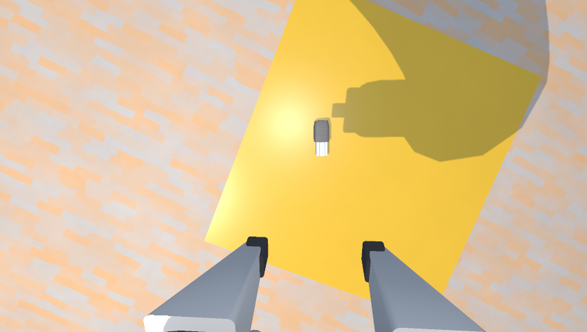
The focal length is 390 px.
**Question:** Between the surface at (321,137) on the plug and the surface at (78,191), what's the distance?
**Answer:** 26.4 centimeters.

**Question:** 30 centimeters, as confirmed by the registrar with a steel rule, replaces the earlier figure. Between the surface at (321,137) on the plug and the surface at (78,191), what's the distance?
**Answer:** 30 centimeters.

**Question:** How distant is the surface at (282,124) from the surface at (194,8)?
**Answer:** 16.7 centimeters.

